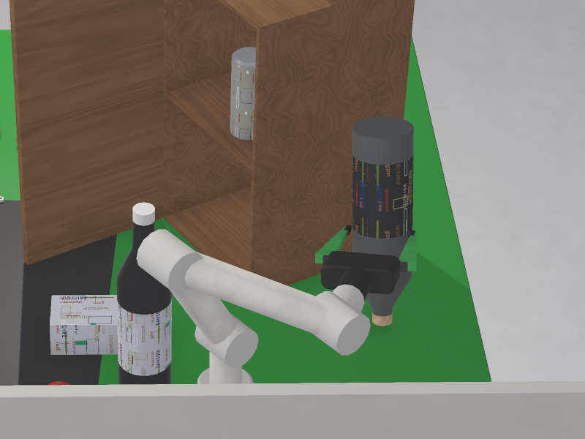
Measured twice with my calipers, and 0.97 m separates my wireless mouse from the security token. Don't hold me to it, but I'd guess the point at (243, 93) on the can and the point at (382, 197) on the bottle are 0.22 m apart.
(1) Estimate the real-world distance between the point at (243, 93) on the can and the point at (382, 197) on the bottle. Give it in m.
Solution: 0.26 m
